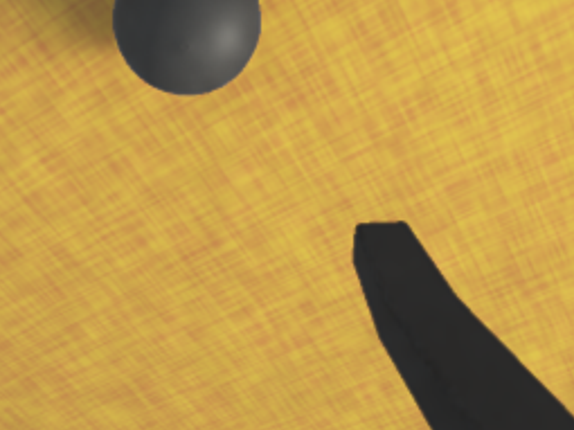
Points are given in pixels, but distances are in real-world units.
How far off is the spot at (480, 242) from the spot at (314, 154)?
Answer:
Roughly 0.072 metres in a straight line.
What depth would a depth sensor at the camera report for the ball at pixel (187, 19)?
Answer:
Roughly 0.157 metres.
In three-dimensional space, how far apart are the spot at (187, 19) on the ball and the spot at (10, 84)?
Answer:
Looks like 0.077 metres.
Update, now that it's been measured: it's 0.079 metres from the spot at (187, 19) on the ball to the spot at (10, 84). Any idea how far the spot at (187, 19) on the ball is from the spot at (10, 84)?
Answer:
It comes to 0.079 metres.
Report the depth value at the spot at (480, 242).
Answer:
0.259 metres from the camera.
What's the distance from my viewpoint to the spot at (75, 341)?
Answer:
It's 0.269 metres away.
